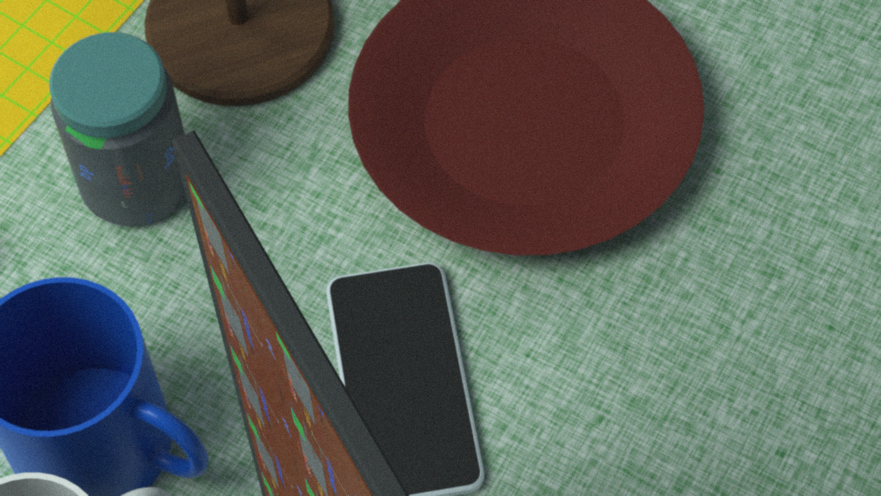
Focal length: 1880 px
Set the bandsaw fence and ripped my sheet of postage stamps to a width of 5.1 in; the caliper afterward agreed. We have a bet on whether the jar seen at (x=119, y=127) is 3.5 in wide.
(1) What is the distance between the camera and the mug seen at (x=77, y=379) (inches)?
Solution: roughly 40.9 in
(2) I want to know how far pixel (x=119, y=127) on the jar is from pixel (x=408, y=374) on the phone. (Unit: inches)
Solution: roughly 8.1 in
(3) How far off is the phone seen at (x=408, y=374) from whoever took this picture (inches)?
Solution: roughly 40.7 in
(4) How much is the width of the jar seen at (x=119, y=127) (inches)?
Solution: roughly 2.6 in
